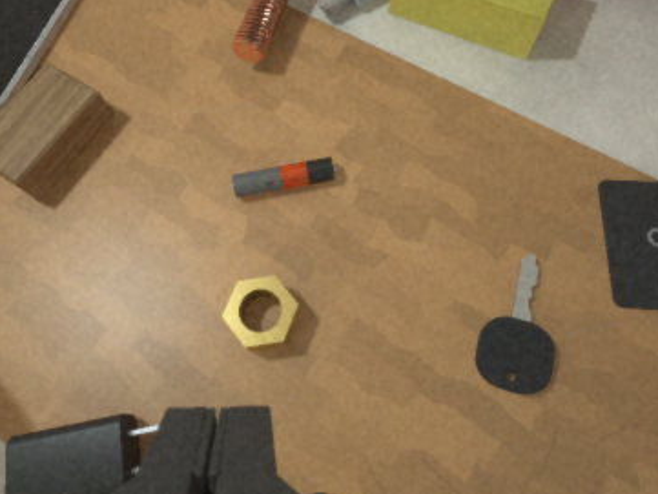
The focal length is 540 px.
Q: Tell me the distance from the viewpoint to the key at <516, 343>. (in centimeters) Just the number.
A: 21.1
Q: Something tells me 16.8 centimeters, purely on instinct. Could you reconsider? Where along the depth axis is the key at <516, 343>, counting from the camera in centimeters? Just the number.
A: 21.1
